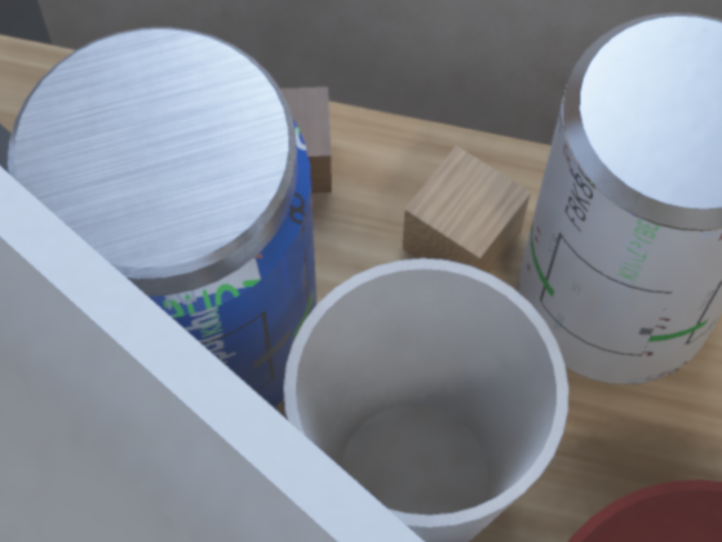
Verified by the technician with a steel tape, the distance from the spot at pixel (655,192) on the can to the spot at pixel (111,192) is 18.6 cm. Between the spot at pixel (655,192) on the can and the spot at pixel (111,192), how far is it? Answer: 18.6 cm
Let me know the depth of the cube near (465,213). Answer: 63.5 cm
